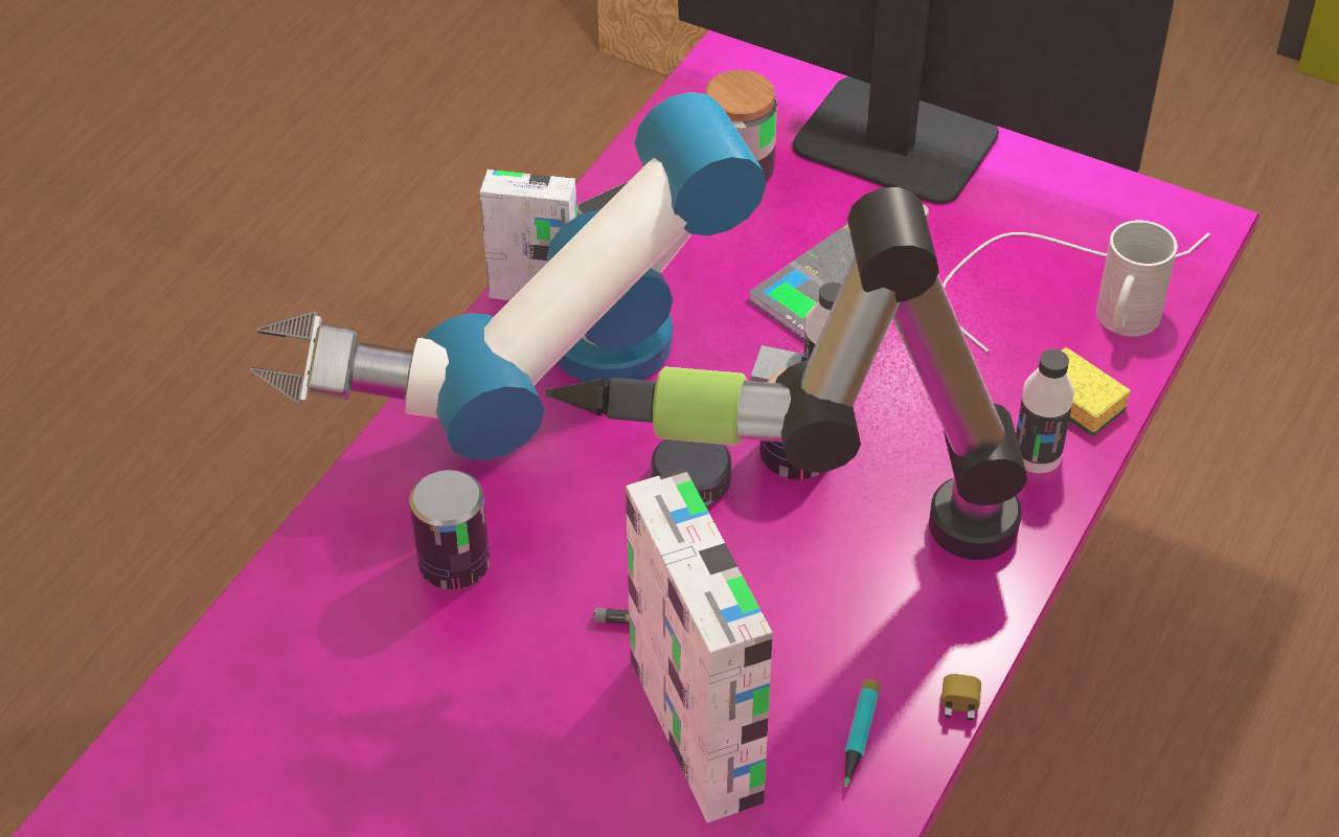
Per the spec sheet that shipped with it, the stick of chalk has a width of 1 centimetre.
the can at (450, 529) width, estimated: 7 centimetres
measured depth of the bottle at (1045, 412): 228 centimetres
